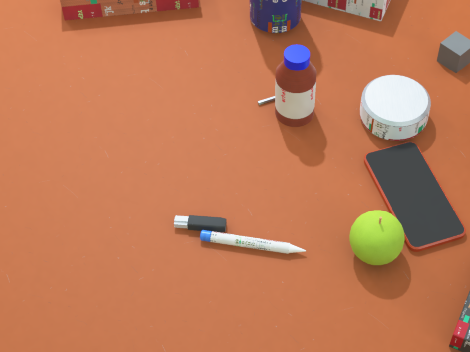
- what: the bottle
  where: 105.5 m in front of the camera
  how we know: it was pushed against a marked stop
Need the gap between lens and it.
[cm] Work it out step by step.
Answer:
105.5 m can't be right, so I'll go by the picture.
True size ≈ 4.8 cm
Edges: (275, 84), (315, 86)
Apparent size = sqrt((315 - 275)^2 + (86 - 84)^2) = 40 px
Focal length ≈ 890 px
Depth = focal length * true size / apparent size = 890 * 4.8 / 40 = 106.8 cm
